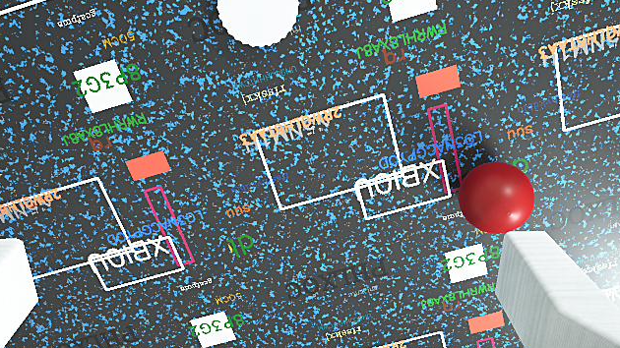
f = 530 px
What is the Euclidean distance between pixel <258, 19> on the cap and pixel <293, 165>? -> Straight line: 12.1 cm.
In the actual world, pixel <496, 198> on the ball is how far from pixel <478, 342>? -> It comes to 18.8 cm.
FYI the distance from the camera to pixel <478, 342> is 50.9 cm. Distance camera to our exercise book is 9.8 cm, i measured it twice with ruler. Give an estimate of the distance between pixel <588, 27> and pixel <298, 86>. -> It comes to 22.2 cm.
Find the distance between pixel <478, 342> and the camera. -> The stated value is 50.9 cm.
